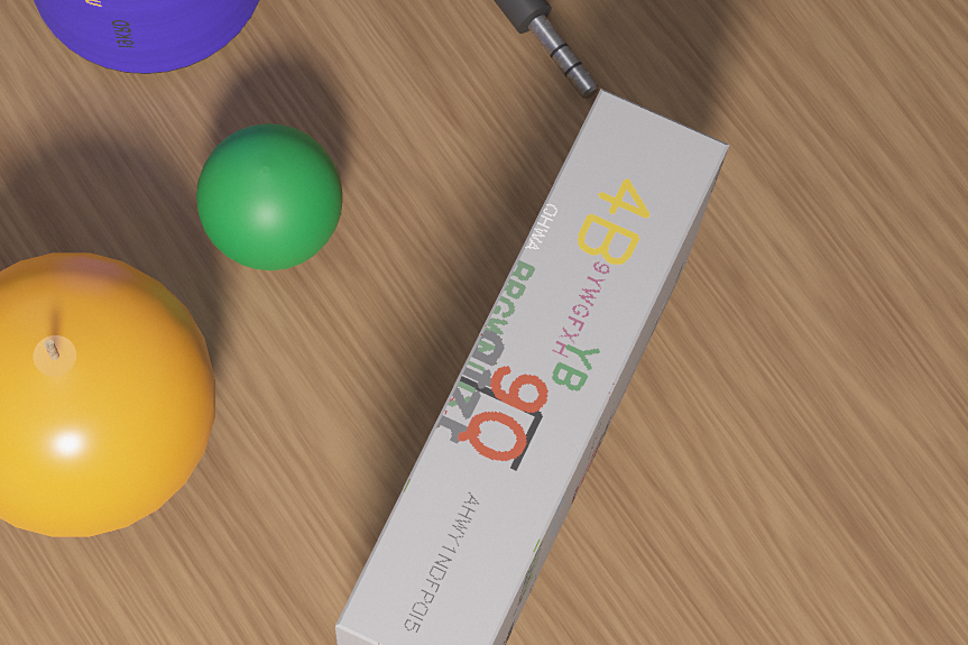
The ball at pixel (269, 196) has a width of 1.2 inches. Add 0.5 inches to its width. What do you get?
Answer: 1.7 inches
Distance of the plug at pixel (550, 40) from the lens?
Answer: 20 inches
